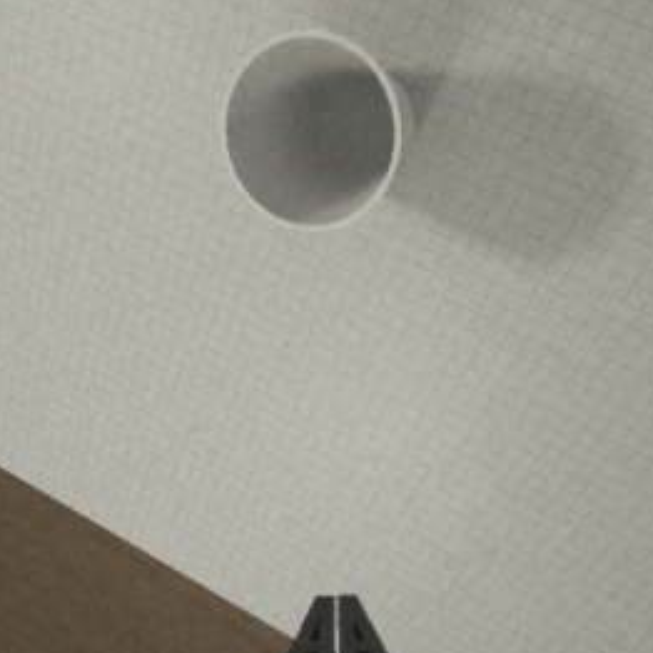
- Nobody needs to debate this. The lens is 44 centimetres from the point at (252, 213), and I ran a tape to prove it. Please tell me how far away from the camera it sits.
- 44 centimetres
